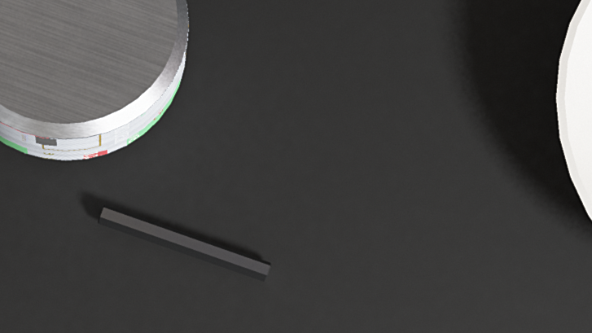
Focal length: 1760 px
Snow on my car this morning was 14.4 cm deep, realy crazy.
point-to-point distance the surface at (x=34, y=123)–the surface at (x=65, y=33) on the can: 3.3 cm
